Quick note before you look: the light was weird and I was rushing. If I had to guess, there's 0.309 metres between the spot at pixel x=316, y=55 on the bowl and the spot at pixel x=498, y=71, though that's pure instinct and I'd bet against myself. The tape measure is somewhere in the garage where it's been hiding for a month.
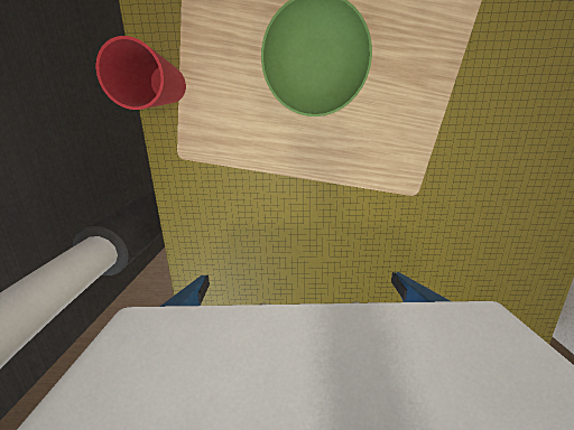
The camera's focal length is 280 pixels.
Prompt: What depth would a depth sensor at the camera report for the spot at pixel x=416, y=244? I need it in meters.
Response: 0.466 m

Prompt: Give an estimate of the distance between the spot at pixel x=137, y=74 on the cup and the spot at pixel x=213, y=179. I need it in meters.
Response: 0.164 m

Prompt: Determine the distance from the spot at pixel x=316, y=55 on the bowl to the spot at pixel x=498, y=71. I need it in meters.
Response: 0.247 m

